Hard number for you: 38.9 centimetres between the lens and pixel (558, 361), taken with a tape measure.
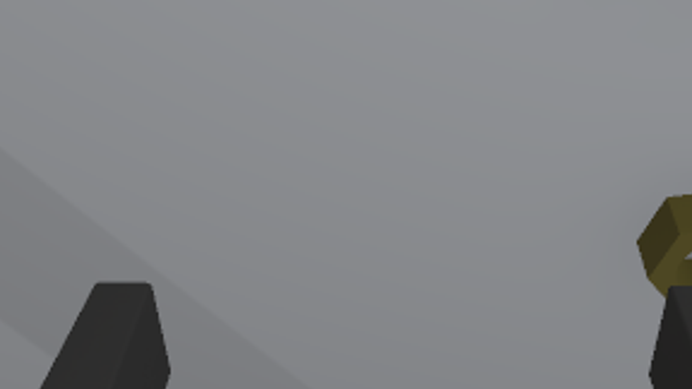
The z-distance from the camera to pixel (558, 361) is 38.9 centimetres.
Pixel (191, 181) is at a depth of 34 centimetres.
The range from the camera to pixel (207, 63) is 30.5 centimetres.
